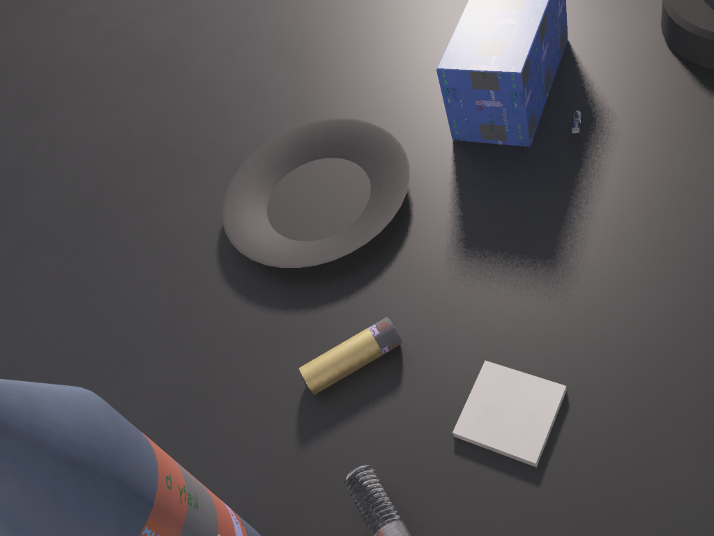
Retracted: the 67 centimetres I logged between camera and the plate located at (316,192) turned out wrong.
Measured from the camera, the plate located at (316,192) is 63 centimetres away.
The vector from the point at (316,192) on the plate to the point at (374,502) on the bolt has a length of 28 centimetres.
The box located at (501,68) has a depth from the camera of 55 centimetres.
